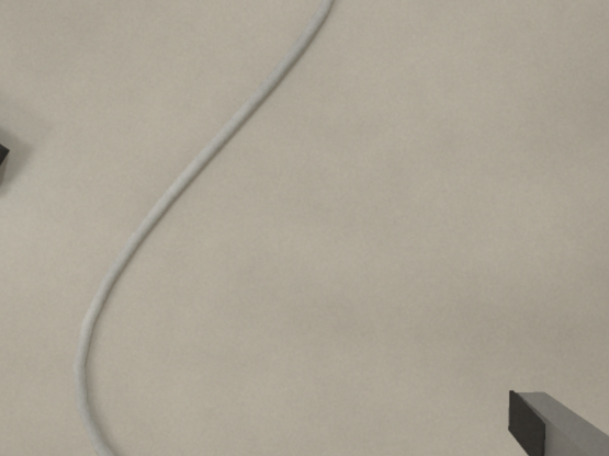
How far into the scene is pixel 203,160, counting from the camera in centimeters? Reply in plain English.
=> 21.9 cm, roughly.
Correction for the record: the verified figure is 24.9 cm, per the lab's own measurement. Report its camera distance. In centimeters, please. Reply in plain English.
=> From what you told me, 24.9 cm.
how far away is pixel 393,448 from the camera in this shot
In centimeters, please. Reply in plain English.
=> The camera is 26.4 cm from pixel 393,448.
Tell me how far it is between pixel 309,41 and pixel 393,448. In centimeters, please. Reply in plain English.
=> Straight line: 17.6 cm.
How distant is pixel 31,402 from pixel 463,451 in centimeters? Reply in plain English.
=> I get 18.6 cm.
